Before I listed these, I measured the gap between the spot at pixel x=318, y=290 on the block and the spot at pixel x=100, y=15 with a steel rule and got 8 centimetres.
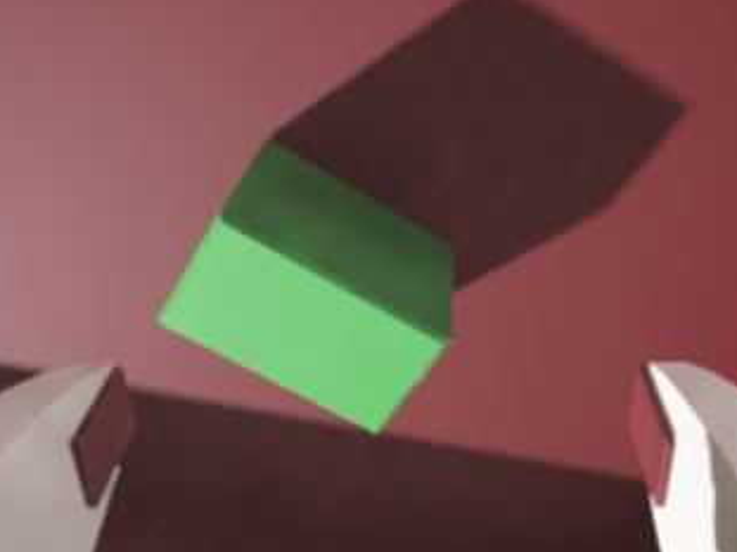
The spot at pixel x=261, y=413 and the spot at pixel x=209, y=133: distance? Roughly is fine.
8 centimetres

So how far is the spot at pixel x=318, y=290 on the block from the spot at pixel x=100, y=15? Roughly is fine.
8 centimetres

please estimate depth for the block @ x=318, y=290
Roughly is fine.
16 centimetres

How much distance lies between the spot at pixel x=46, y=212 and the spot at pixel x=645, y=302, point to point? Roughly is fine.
15 centimetres

